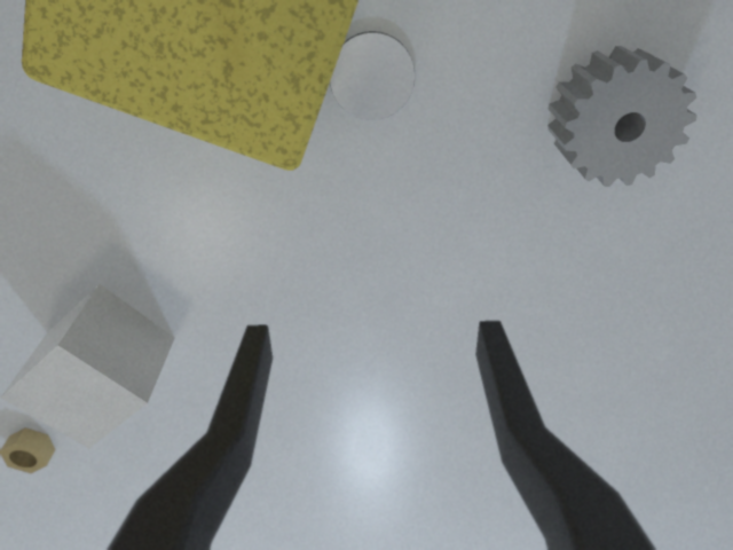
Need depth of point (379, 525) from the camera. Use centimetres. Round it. 27 centimeters
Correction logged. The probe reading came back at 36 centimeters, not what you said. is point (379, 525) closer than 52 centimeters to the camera yes
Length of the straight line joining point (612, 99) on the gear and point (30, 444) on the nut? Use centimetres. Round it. 32 centimeters
